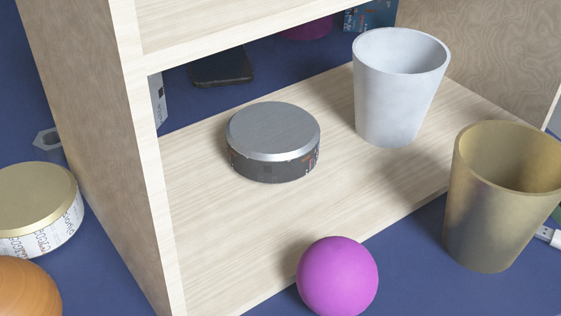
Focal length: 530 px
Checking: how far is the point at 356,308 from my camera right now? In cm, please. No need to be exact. Maybe 35 cm.
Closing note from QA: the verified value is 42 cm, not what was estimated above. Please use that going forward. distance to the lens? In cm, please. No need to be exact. You said it's 42 cm.
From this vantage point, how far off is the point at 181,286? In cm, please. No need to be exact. 38 cm from the camera.
